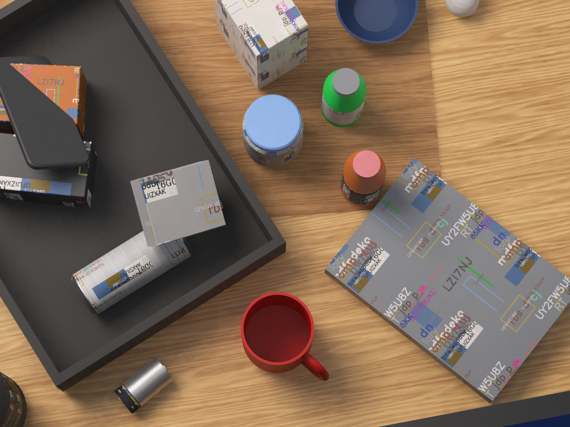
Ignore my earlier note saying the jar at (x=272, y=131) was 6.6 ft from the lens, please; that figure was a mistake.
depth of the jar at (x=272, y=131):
7.1 ft
